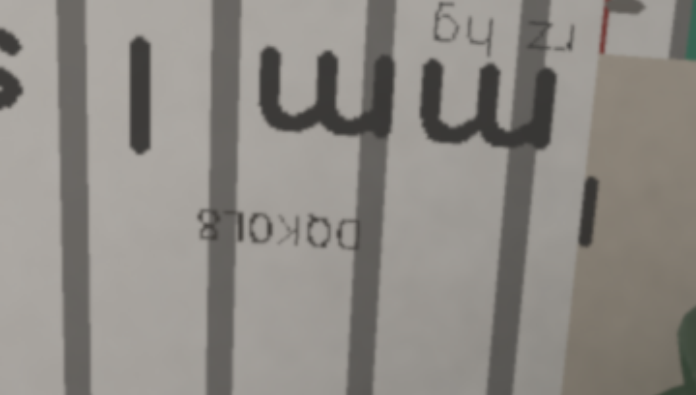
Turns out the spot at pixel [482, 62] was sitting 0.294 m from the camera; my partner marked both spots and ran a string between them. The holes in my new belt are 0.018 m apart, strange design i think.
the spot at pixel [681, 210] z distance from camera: 0.301 m.
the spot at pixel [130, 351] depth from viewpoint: 0.322 m.
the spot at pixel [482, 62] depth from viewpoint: 0.294 m.
